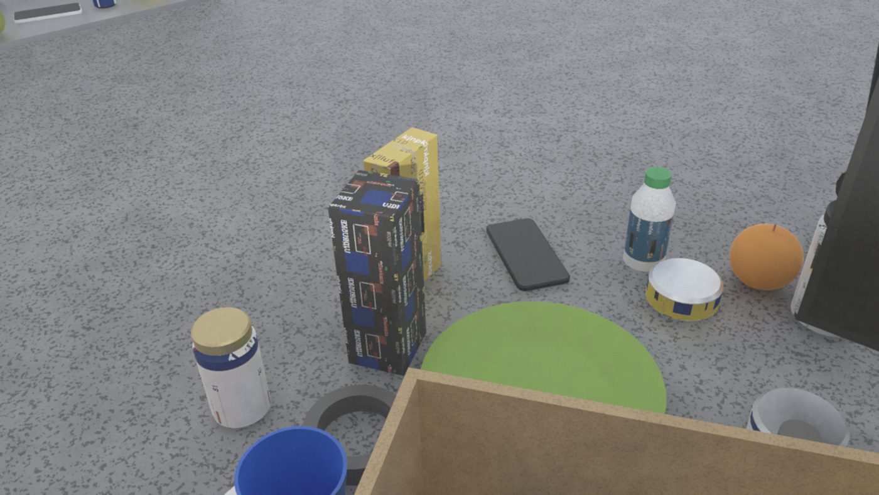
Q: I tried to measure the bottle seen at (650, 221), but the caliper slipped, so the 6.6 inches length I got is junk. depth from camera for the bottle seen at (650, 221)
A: 35.3 inches
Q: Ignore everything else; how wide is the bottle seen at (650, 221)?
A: 2 inches
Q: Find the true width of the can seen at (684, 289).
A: 3.2 inches
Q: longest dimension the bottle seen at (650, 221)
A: 5.3 inches
